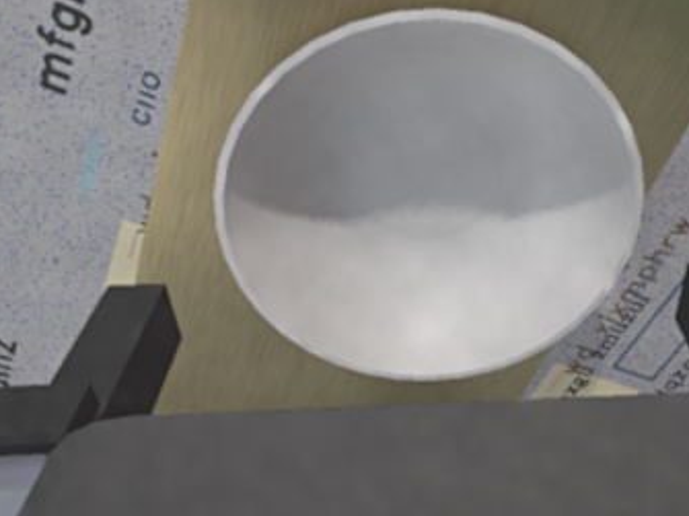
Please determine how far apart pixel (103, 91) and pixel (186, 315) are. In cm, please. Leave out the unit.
11.1
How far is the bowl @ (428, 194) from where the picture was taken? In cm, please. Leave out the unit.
28.1
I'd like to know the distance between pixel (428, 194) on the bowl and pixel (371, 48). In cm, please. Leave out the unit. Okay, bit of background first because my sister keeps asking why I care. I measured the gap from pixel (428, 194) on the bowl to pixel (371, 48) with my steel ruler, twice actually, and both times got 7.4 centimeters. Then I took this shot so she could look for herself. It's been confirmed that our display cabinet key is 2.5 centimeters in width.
7.4
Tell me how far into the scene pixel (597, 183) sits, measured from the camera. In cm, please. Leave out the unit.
24.9
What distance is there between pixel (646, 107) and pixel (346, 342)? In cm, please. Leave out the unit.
15.9
